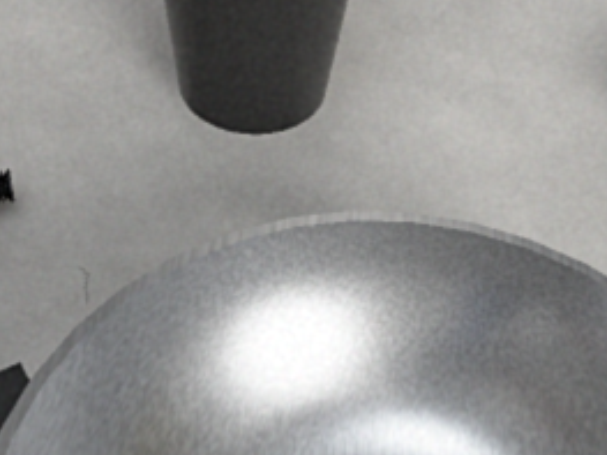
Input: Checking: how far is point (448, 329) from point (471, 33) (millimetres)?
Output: 149
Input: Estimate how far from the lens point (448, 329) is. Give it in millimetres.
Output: 288
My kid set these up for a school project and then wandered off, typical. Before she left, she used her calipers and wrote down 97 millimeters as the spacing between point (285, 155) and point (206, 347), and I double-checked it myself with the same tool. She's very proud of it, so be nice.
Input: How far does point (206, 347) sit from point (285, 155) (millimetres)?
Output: 97
